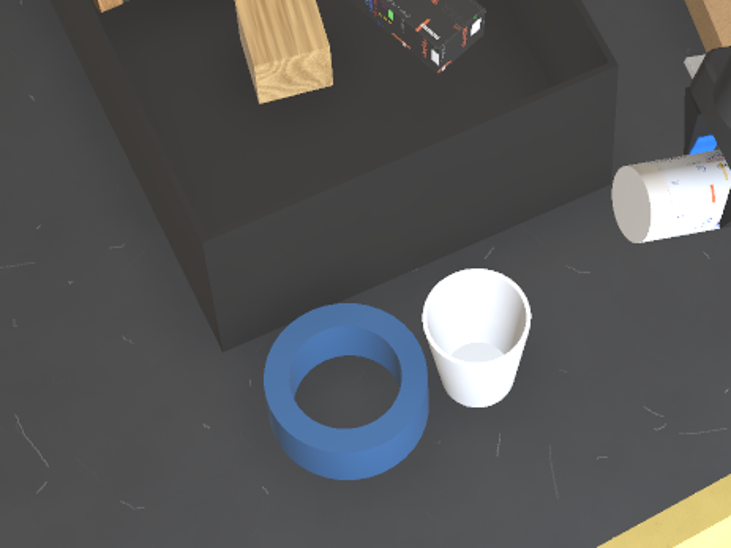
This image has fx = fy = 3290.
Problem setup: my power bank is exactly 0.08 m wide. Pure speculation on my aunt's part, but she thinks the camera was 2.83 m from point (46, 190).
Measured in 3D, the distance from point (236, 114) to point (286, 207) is 0.24 m.
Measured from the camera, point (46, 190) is 2.34 m away.
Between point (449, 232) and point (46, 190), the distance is 0.29 m.
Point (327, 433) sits 2.2 m from the camera.
